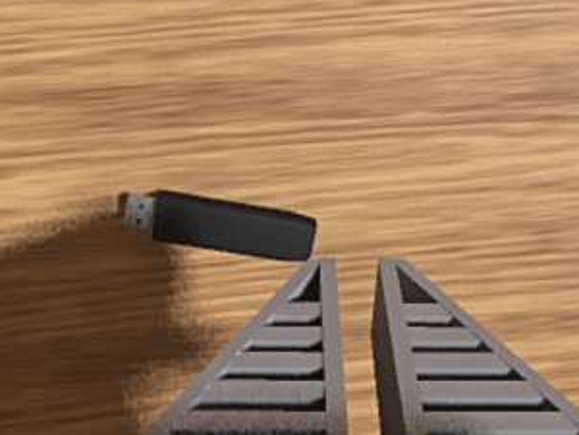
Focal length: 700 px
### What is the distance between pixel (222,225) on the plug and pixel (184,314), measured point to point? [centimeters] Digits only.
2.9

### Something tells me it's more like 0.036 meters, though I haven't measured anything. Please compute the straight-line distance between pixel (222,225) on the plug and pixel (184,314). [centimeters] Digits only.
2.9

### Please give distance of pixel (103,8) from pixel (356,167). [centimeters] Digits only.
7

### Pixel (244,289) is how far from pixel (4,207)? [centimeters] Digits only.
6.1

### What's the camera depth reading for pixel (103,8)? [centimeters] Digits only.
15.6

